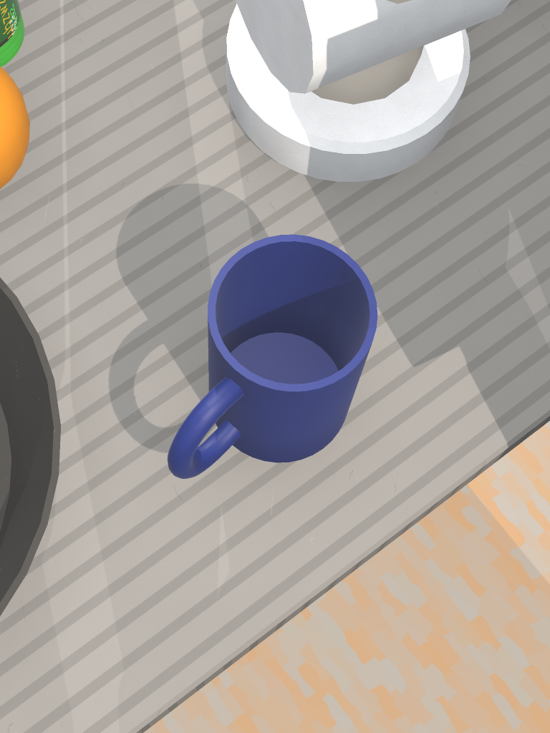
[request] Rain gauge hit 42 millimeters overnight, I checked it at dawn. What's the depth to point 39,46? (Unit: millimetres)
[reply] 595 millimeters
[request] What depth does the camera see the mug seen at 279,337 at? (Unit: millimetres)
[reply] 542 millimeters
